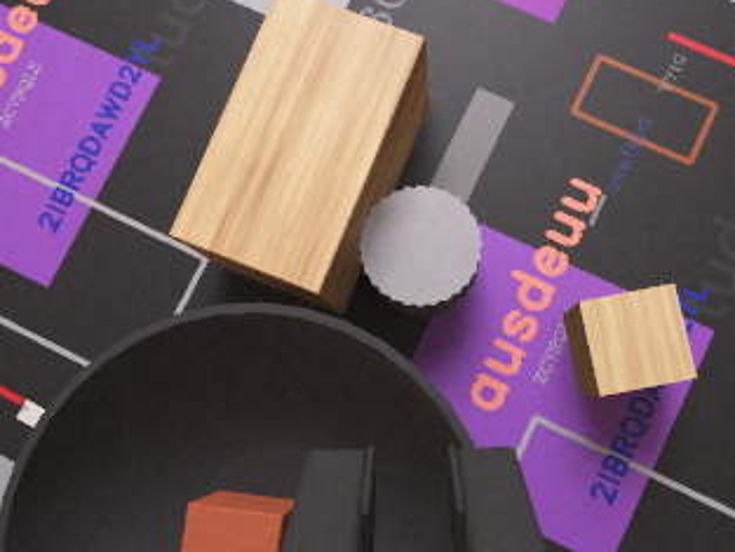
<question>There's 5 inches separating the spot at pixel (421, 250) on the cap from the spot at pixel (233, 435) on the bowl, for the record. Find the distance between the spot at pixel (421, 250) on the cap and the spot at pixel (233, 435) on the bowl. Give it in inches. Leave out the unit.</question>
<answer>5</answer>
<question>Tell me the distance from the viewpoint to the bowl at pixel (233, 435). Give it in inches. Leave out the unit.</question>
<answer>12</answer>
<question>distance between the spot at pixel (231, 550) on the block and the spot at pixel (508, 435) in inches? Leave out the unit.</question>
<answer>5</answer>
